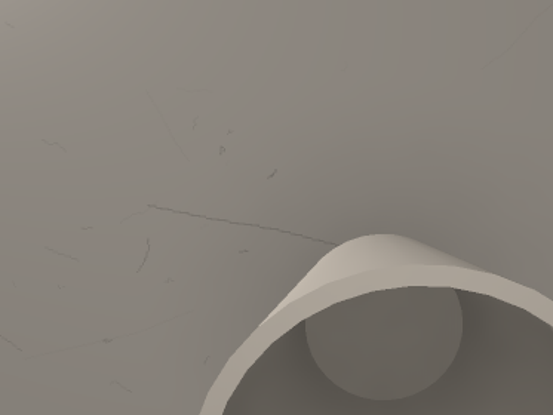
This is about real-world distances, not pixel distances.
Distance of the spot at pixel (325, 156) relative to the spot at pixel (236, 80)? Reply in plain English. Somewhere around 3 cm.
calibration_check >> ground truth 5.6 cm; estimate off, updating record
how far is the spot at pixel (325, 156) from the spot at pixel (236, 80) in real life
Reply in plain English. Straight line: 5.6 cm.
